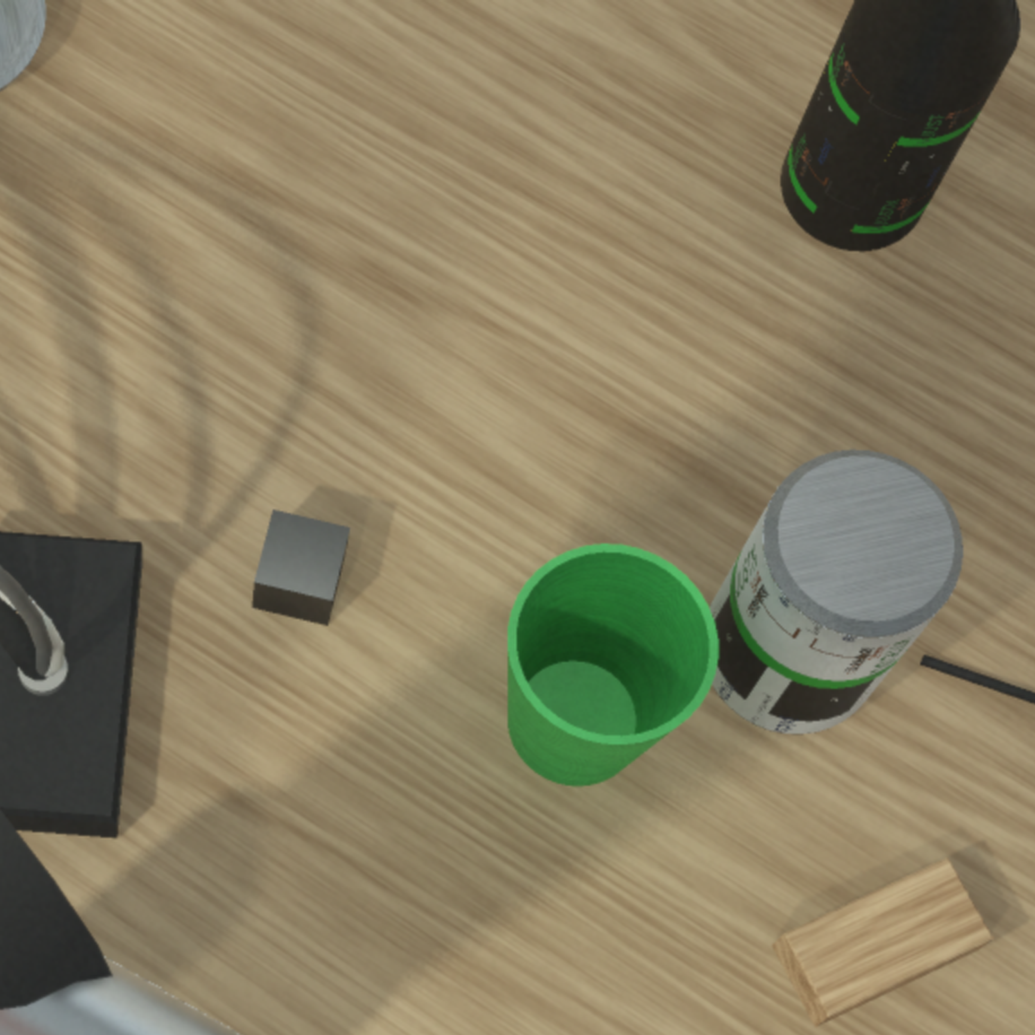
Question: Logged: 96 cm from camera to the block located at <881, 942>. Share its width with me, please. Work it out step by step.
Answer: Depth = 96.0 cm (as stated)
Endpoints: (862, 898), (903, 985)
Size in the image = √((903 − 862)² + (985 − 898)²) = 96 px
Focal length ≈ 2730 px
Actual size = depth × size in the image / focal length = 96.0 × 96 / 2730 = 3.4 cm
